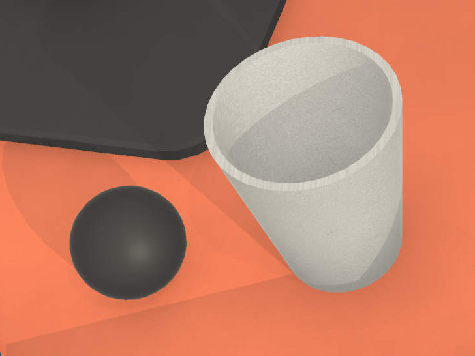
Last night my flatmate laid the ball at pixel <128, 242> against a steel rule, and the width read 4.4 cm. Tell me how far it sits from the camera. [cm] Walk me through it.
True size ≈ 4.4 cm, as given
Edges: (71, 257), (184, 228)
Apparent size = √((184 - 71)² + (257 - 228)²) = 117 px
Focal length ≈ 990 px
Distance = focal length · true size / apparent size = 990 · 4.4 / 117 = 37.2 cm
